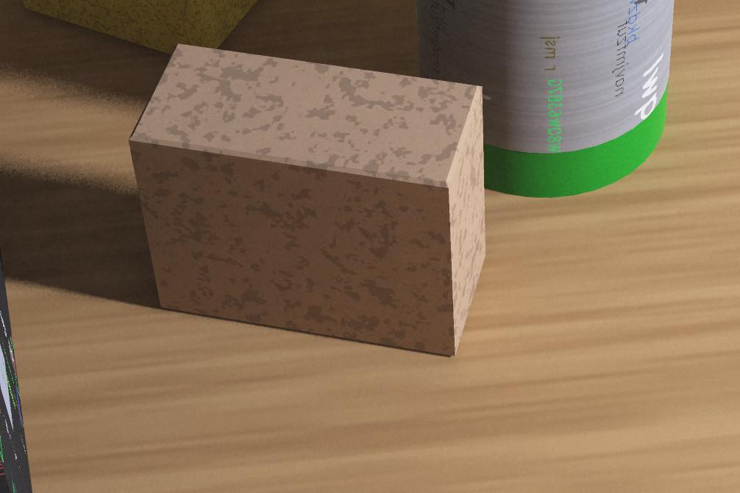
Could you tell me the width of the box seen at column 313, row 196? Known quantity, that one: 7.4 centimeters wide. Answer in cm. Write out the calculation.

Physical size = 7.4 cm (your figure)
Answer: 7.4 cm
